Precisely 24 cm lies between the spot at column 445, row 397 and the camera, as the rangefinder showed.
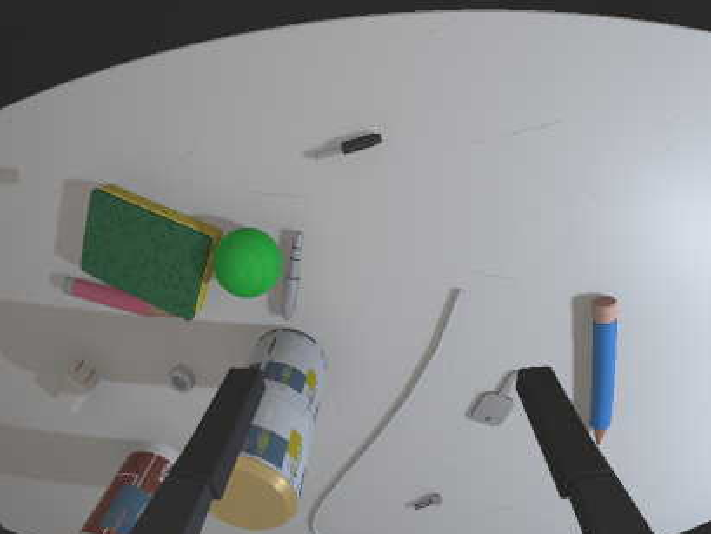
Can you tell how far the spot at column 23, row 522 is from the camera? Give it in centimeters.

That's 34.6 cm.

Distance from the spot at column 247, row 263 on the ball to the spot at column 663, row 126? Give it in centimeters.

It comes to 22.5 cm.

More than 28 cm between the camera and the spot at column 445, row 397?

Nope.

